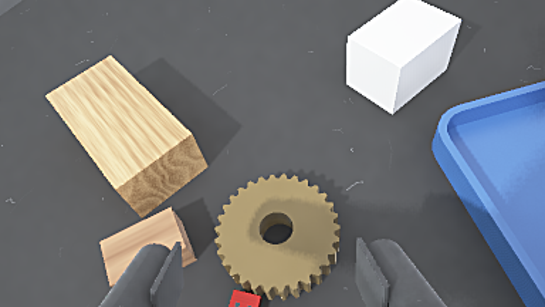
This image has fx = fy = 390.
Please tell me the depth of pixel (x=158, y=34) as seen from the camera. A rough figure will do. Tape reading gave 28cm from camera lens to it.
28cm.
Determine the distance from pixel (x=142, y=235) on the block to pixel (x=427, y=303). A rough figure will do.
About 12cm.
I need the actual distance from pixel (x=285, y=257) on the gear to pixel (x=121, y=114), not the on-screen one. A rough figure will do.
About 11cm.
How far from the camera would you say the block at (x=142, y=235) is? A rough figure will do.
About 17cm.
